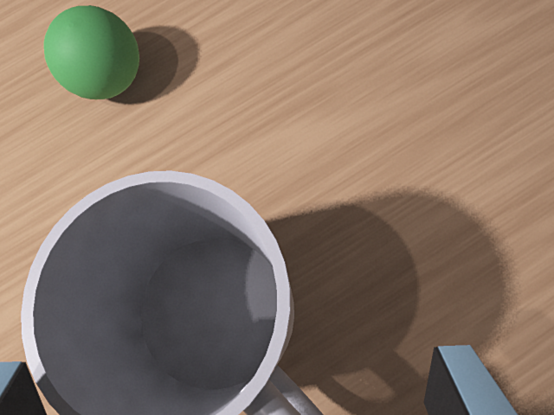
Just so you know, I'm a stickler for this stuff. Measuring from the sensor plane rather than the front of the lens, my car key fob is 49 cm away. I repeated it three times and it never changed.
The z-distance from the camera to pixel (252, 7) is 22 cm.
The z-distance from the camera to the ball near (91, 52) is 18 cm.
